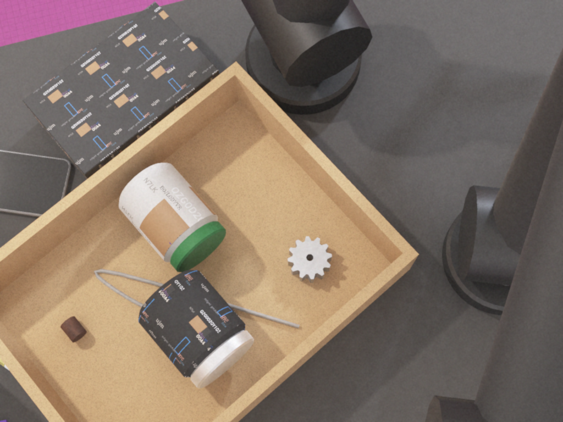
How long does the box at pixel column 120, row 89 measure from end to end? roughly 19.4 centimetres
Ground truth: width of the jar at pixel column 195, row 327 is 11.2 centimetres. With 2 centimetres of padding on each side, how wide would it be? 15.2 centimetres
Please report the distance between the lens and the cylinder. roughly 92.1 centimetres
